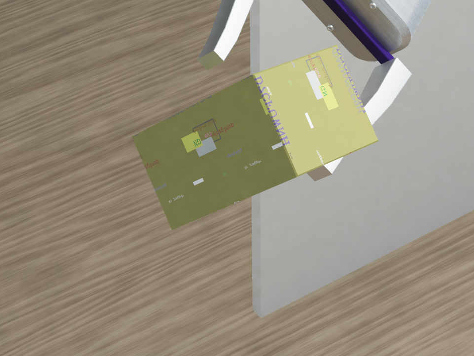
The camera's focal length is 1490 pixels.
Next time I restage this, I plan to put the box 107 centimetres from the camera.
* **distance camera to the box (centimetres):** 88
